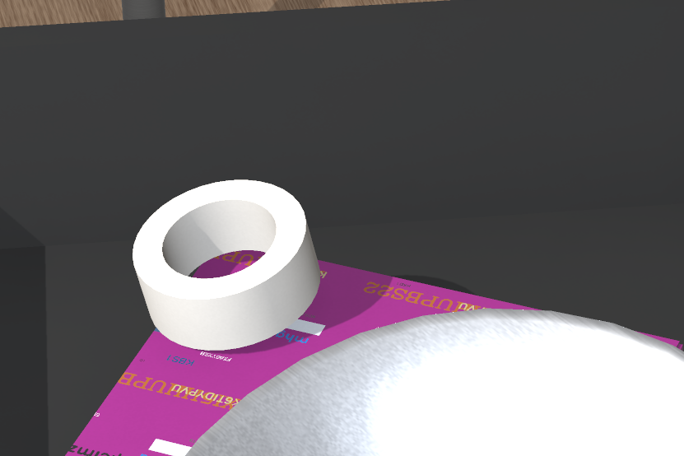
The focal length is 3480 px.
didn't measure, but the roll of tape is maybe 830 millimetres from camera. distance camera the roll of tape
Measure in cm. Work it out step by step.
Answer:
Physical size ~ 4.7 cm
Edge pixels: (142, 288), (311, 241)
Apparent size = sqrt((311 - 142)**2 + (288 - 241)**2) = 175 px
Distance from the camera = focal length * physical size / apparent size = 3480 * 4.7 / 175 = 93.5 cm
